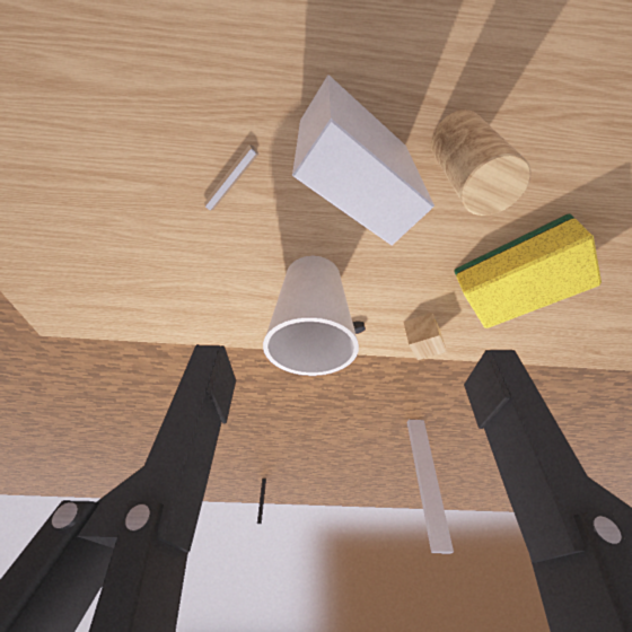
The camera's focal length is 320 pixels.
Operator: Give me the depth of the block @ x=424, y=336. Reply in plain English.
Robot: The z-distance from the camera to the block @ x=424, y=336 is 30 cm.
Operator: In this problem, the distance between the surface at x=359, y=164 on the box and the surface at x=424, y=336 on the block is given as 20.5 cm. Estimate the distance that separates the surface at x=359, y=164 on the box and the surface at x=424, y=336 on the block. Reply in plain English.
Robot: The distance from the surface at x=359, y=164 on the box to the surface at x=424, y=336 on the block is 20.5 cm.
